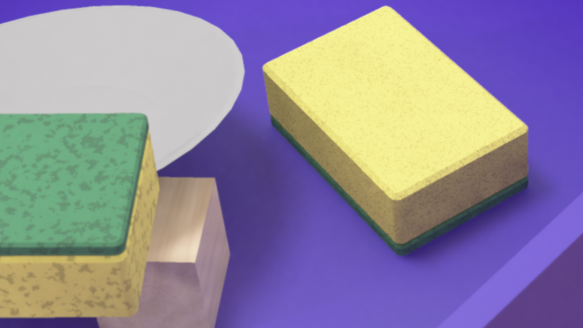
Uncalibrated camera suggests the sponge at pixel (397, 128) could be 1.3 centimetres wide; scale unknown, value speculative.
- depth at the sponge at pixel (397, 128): 62.4 centimetres
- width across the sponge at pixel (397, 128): 7.1 centimetres
